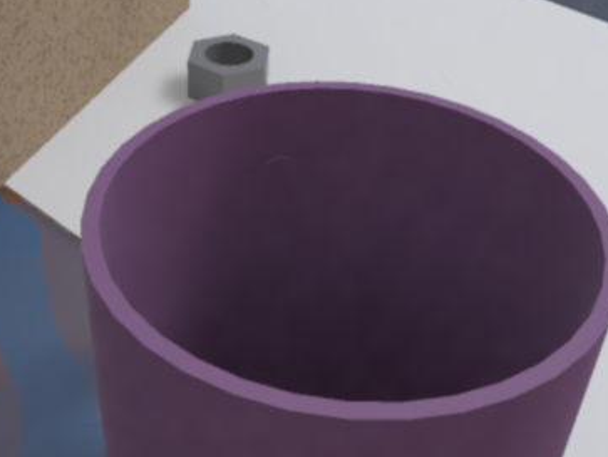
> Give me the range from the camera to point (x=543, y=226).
Around 18.3cm
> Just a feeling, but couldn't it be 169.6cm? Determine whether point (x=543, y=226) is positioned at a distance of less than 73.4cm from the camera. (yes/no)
Yes
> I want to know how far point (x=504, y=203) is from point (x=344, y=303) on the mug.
Around 5.5cm
